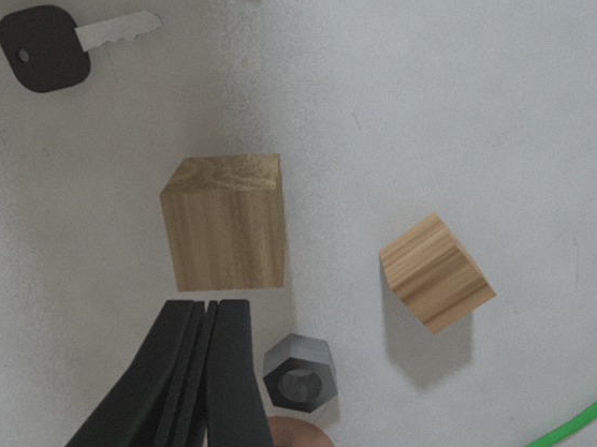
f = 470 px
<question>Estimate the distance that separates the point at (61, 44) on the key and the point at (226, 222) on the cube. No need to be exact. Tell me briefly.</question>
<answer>Looks like 7cm.</answer>
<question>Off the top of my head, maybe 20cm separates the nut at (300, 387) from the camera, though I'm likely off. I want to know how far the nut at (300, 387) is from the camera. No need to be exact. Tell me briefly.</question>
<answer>Approximately 19cm.</answer>
